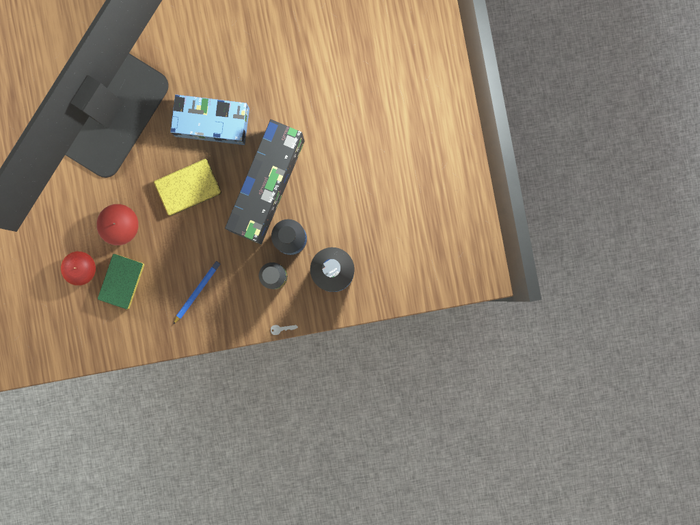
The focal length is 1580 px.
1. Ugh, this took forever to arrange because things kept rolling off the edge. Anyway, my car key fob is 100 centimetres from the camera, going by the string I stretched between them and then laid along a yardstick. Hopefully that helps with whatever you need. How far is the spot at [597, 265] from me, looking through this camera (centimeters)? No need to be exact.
Around 363 centimetres.
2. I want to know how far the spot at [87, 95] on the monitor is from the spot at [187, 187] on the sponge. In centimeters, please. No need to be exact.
Around 32 centimetres.
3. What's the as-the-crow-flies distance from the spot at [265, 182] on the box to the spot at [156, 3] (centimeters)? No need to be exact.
Around 38 centimetres.
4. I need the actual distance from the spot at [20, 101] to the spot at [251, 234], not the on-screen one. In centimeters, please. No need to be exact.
Around 53 centimetres.
